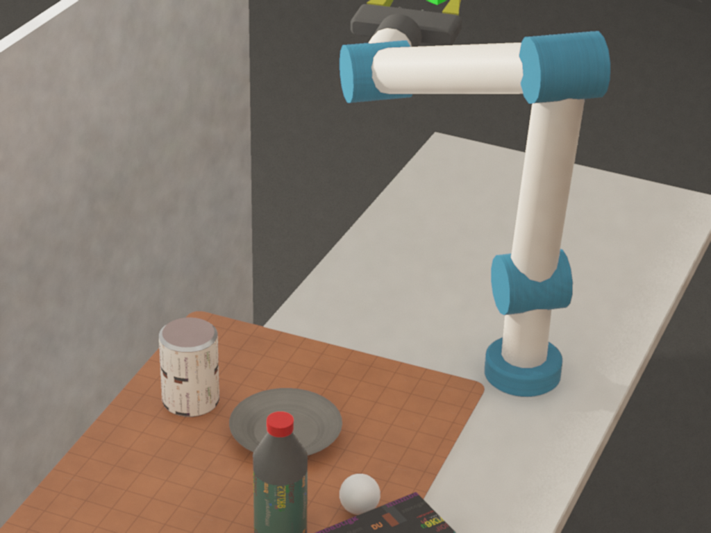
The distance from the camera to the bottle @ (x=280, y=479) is 1.83 metres.
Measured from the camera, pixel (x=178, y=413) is 2.1 metres away.
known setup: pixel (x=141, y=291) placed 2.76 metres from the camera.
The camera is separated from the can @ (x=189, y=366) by 2.09 metres.
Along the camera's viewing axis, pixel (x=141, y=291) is 2.76 metres out.
